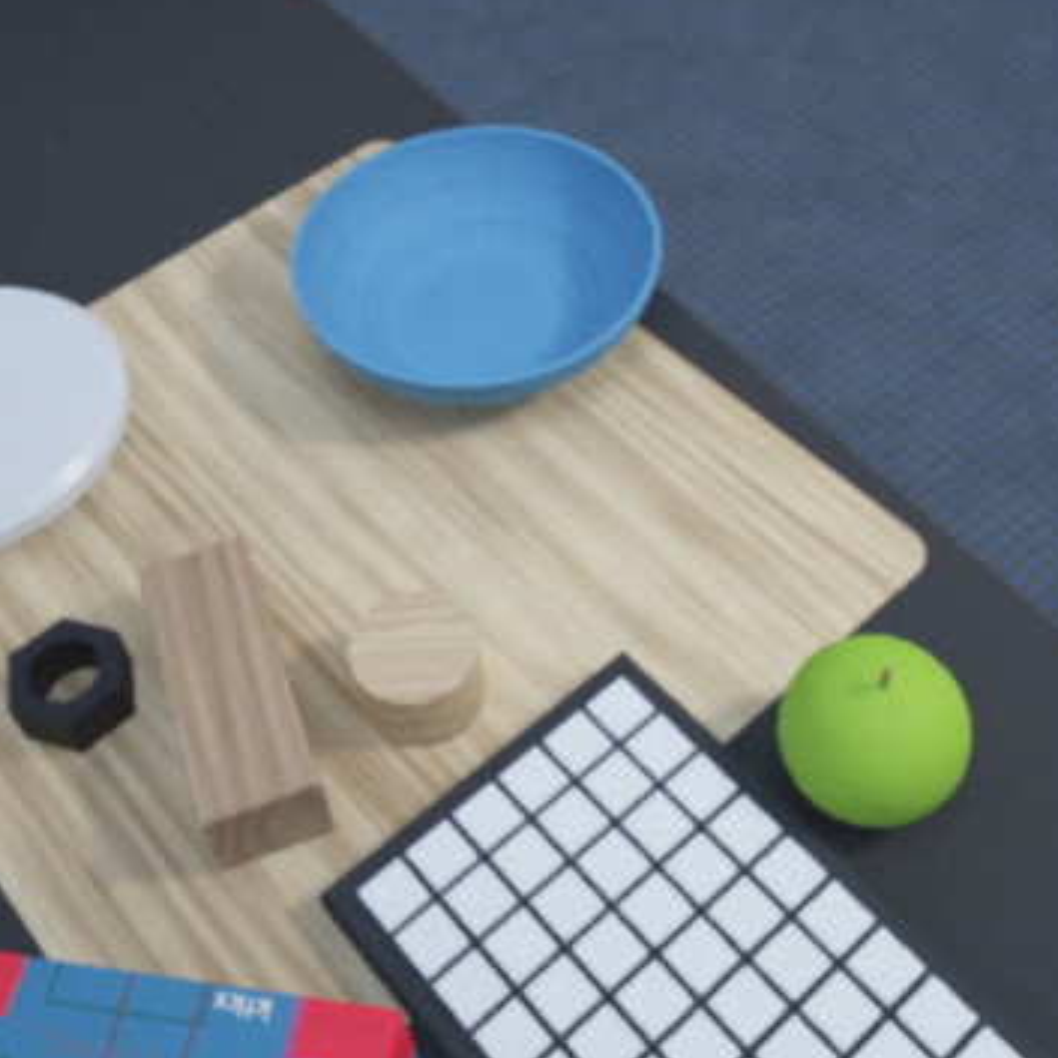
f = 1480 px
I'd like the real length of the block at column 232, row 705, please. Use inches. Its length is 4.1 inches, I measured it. The overall length of the block at column 232, row 705 works out to 4.1 inches.
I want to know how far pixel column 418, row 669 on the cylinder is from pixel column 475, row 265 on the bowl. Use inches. A string stretched from pixel column 418, row 669 on the cylinder to pixel column 475, row 265 on the bowl would measure 8.4 inches.
